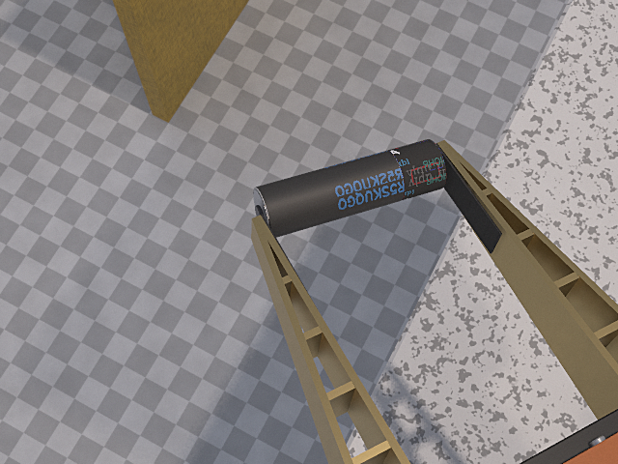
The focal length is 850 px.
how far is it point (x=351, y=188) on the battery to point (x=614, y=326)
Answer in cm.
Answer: approximately 9.4 centimetres
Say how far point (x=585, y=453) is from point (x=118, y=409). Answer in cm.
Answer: approximately 109.4 centimetres
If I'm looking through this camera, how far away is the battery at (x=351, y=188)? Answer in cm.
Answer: approximately 28.5 centimetres
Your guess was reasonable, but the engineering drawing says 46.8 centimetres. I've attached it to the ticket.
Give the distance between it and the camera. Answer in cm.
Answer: 46.8 centimetres
